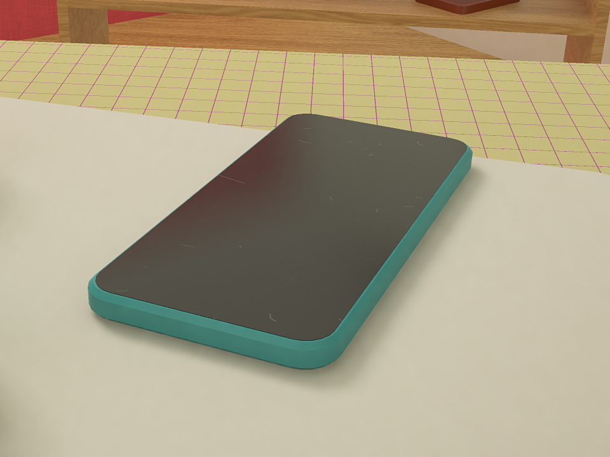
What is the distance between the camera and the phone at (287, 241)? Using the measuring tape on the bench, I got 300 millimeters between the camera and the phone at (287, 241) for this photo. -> 300 millimeters.
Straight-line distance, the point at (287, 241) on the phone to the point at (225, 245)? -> 18 millimeters.
